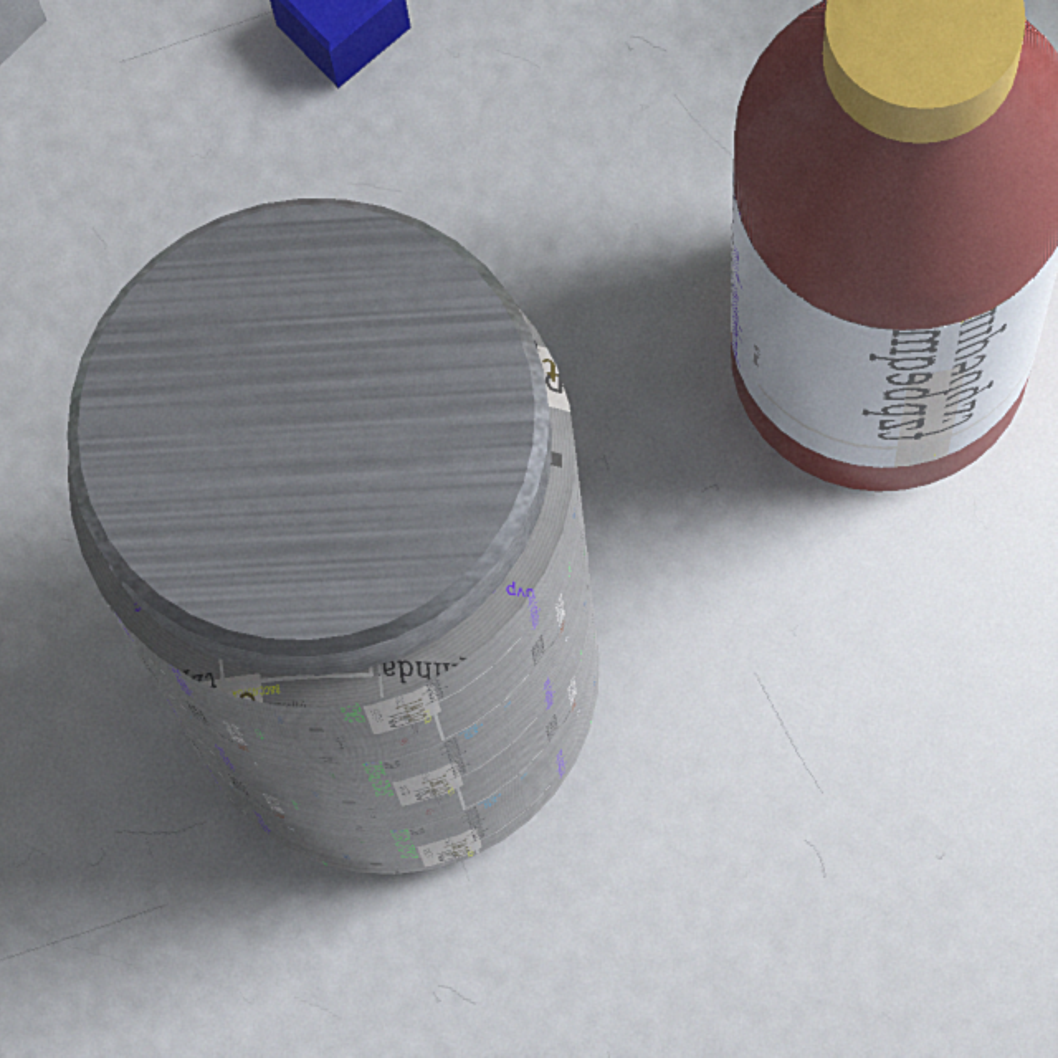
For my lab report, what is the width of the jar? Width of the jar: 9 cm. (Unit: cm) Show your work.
True size = 9.0 cm (from the question)
There's nothing to calculate: the width is 9.0 cm.
